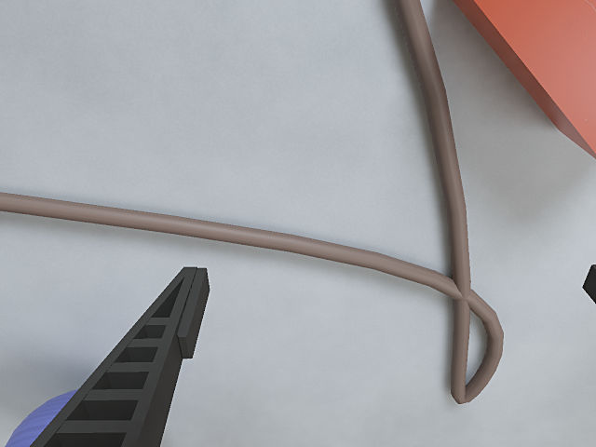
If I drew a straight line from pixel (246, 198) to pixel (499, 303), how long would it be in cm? 11.9 cm
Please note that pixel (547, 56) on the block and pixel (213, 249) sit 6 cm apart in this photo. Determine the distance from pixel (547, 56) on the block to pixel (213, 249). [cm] 6 cm
